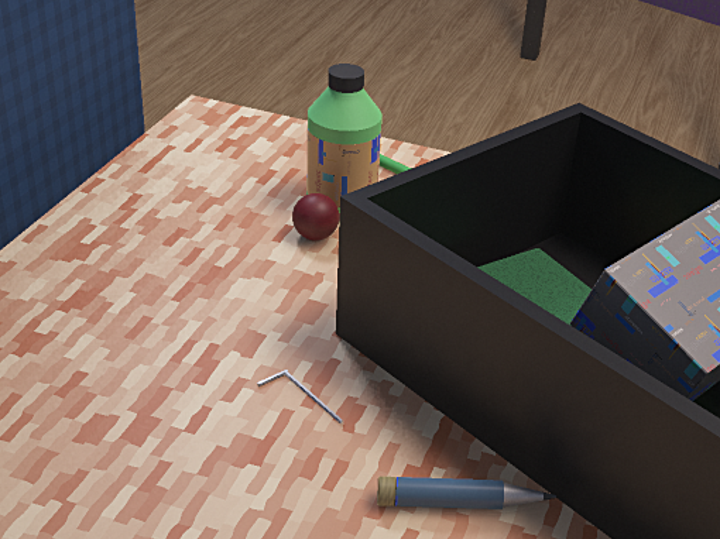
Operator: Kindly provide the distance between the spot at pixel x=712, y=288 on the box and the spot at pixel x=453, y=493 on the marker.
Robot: 206 millimeters
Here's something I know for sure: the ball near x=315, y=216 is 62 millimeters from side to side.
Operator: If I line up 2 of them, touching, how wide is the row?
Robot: 124 millimeters
